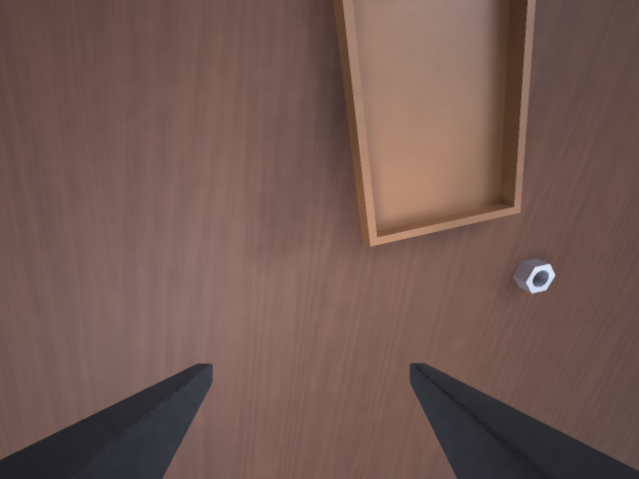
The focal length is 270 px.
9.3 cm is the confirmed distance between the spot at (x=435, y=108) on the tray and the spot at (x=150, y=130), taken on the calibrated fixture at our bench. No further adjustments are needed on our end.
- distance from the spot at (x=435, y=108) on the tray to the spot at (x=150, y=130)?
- 9.3 cm.
